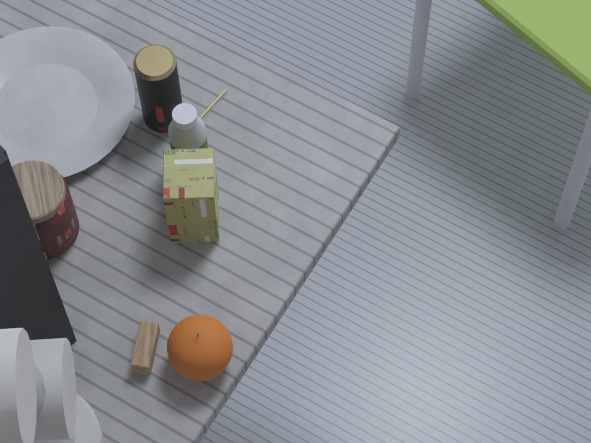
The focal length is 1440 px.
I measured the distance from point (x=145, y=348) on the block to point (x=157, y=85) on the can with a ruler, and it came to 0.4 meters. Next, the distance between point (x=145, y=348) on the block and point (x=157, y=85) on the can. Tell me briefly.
According to the information above, 0.4 meters.
